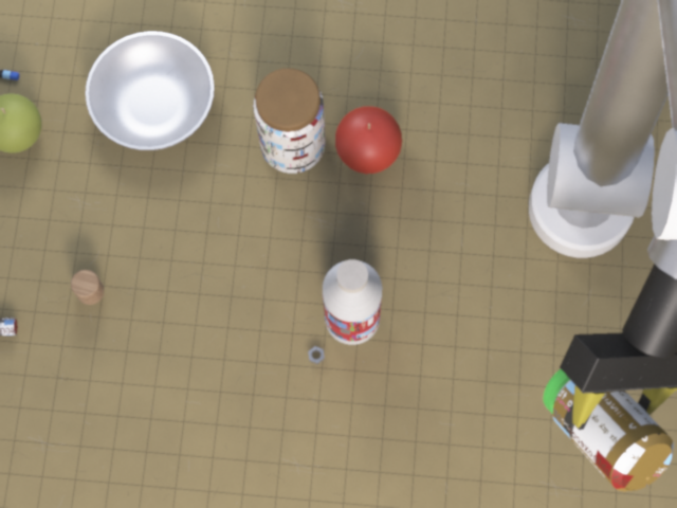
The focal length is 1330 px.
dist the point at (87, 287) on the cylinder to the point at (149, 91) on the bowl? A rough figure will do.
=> 0.25 m.
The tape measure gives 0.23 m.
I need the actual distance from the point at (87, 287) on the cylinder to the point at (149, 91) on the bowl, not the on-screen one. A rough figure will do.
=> 0.23 m.
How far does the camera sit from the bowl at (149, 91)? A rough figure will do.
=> 1.41 m.
